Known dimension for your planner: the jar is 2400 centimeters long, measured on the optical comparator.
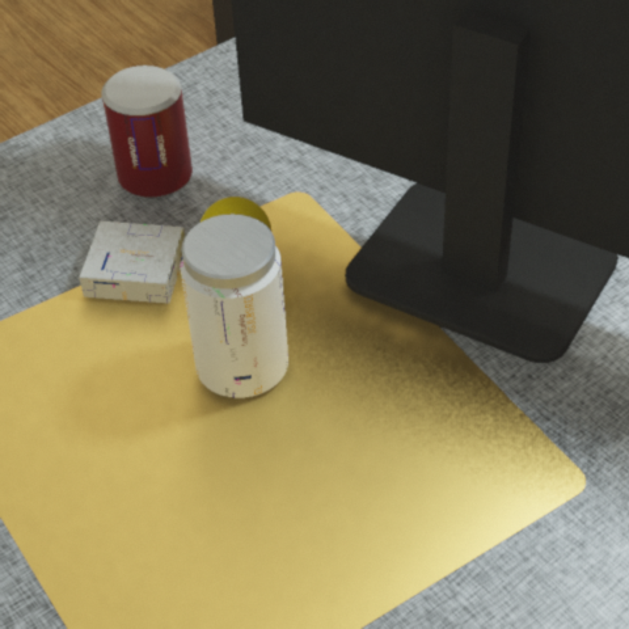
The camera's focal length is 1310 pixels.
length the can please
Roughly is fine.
I'd say 13 centimeters.

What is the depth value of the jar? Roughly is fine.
Roughly 103 centimeters.

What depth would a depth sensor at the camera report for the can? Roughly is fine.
About 123 centimeters.

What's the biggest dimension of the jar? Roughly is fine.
2400 centimeters can't be right. It looks like about 16 centimeters.

